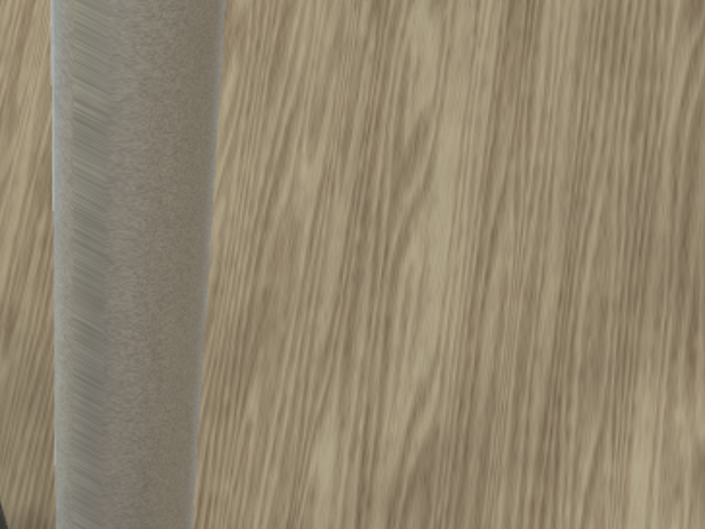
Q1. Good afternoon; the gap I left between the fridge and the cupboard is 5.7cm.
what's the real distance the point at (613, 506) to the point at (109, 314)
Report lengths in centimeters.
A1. 40.5

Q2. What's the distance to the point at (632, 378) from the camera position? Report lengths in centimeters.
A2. 111.4

